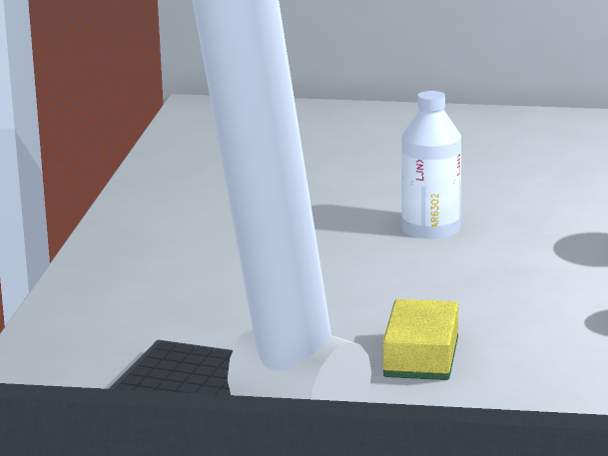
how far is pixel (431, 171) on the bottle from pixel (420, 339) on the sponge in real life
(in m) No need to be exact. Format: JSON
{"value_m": 0.3}
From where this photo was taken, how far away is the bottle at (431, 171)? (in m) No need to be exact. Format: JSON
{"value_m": 2.1}
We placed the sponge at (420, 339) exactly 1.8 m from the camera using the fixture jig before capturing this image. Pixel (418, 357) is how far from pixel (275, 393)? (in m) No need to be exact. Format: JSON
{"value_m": 0.3}
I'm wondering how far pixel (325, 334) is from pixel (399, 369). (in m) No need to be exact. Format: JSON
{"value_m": 0.3}
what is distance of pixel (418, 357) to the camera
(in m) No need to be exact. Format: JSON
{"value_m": 1.8}
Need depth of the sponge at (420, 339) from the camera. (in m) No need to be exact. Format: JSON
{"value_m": 1.8}
